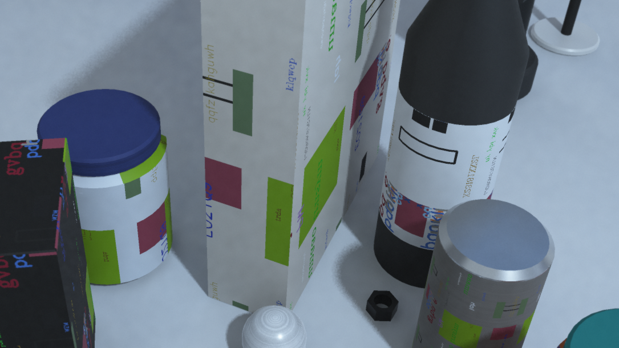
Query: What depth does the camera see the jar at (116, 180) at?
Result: Estimated at 0.526 m.
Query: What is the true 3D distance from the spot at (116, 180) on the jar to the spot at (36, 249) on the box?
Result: I get 0.136 m.
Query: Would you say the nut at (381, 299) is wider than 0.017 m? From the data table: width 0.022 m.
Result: yep
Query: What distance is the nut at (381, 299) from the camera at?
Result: Depth: 0.585 m.
